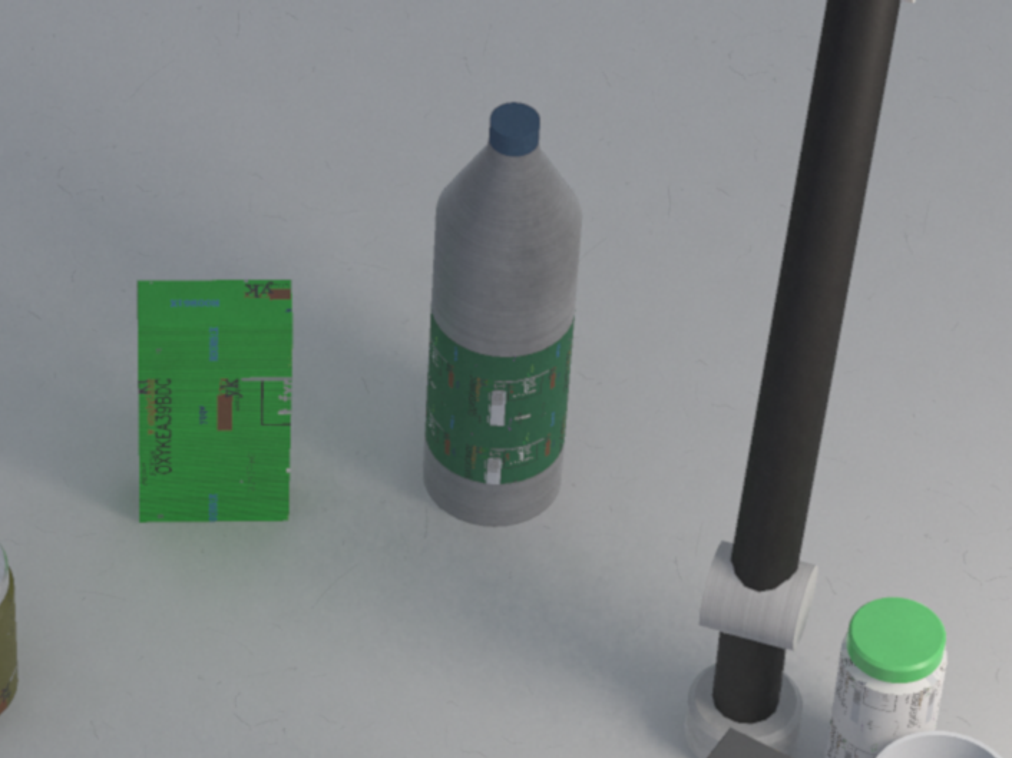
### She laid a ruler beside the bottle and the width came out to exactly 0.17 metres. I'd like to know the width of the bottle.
Edge to edge, the bottle spans 0.17 metres.

